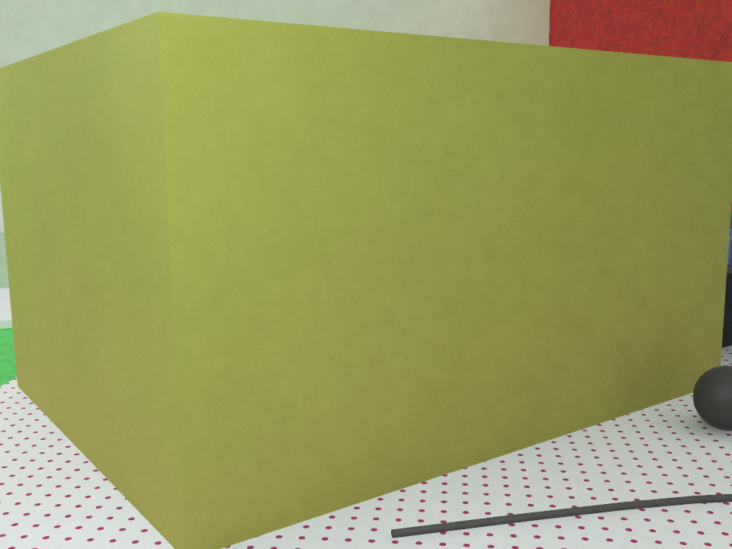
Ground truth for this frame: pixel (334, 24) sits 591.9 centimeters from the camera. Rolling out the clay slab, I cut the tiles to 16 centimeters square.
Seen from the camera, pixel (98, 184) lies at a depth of 49.6 centimeters.
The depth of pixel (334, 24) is 591.9 centimeters.
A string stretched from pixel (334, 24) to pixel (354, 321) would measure 575.4 centimeters.
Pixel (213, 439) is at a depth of 44.1 centimeters.
